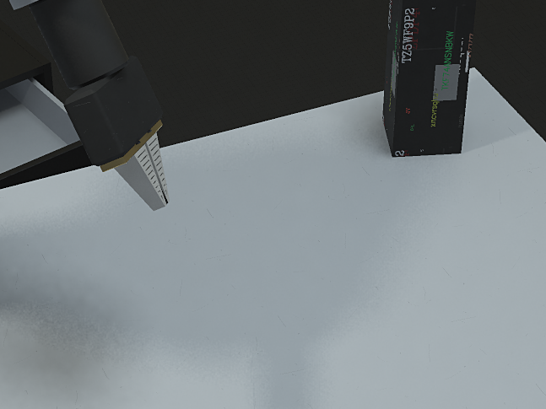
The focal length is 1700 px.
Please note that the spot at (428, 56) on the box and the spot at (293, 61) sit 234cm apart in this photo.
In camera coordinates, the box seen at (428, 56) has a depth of 225cm.
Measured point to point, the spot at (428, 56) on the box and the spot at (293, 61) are 234cm apart.
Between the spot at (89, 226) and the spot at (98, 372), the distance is 28cm.
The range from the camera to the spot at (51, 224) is 223cm.
